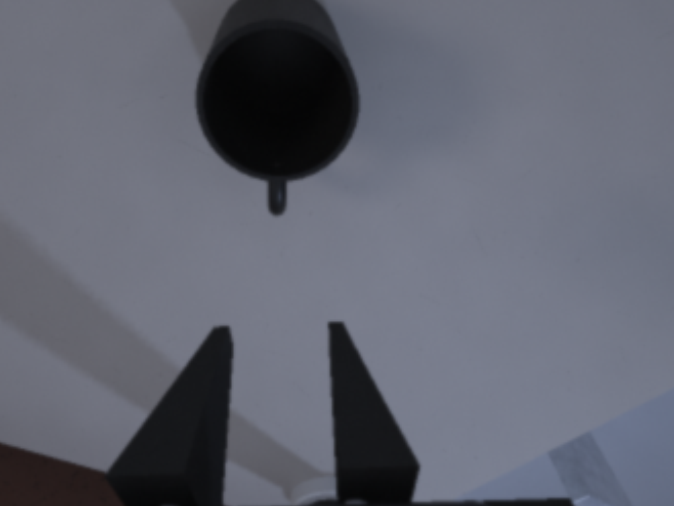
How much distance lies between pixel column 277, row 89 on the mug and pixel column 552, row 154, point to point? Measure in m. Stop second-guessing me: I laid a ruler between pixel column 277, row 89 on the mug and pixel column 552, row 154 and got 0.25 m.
0.25 m
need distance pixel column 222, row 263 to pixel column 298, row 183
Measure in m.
0.119 m
